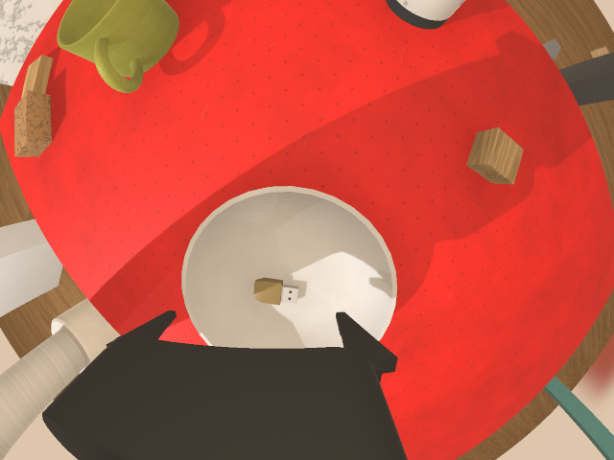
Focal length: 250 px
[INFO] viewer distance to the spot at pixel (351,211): 132 millimetres
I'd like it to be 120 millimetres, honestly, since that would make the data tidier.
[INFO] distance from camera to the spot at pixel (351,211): 132 millimetres
